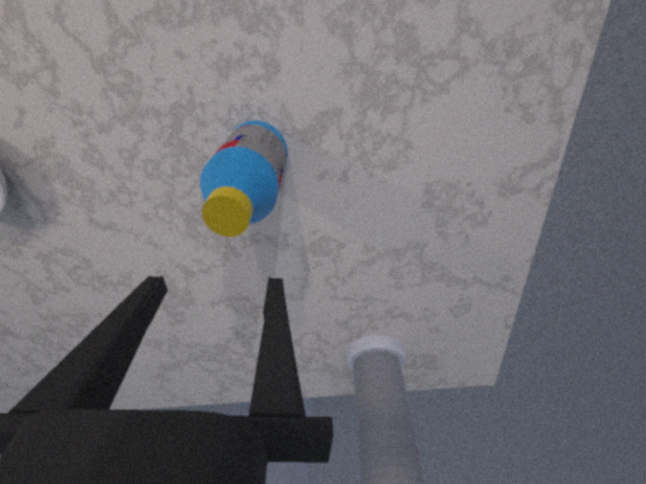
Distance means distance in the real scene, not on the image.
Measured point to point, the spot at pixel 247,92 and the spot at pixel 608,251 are 182.7 cm apart.
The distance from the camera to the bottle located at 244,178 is 19.6 cm.
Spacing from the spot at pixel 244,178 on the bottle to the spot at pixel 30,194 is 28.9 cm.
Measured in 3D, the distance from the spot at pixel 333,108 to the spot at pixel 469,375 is 47.8 cm.
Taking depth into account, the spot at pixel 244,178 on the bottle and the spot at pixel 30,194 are 28.9 cm apart.
